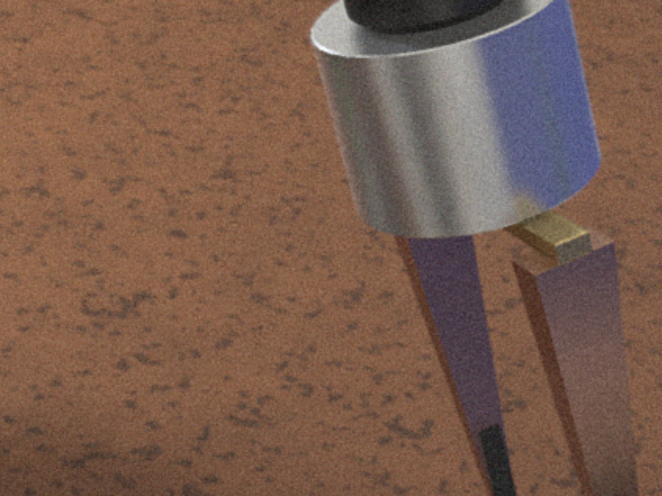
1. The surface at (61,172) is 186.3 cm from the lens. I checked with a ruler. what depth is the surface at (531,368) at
161.2 cm.
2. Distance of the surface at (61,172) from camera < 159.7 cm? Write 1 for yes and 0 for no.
0
